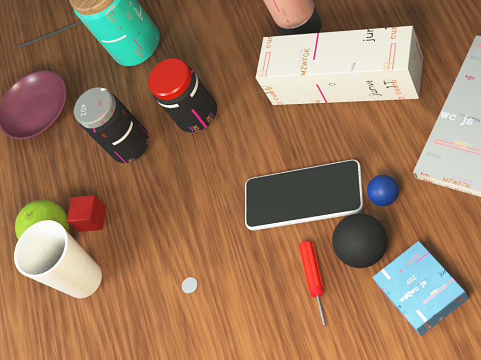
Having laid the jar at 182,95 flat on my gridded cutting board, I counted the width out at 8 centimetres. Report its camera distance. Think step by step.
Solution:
Actual size = 8.0 cm (your figure)
Opposite edges: (164, 110), (200, 80)
Size in pixels = √((200 − 164)² + (110 − 80)²) = 47 px
Focal length ≈ 900 px
Distance = focal length × actual size / size in pixels = 900 × 8.0 / 47 = 153.2 cm
